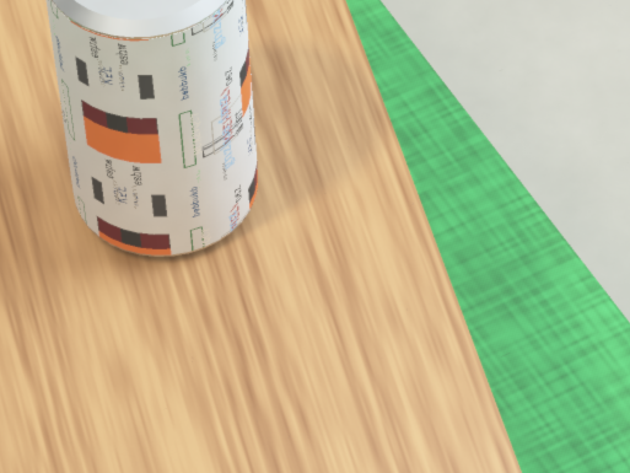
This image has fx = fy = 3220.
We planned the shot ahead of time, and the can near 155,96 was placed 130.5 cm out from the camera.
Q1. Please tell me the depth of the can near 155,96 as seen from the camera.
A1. The depth of the can near 155,96 is 130.5 cm.

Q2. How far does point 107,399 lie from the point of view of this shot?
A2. The depth of point 107,399 is 134.5 cm.

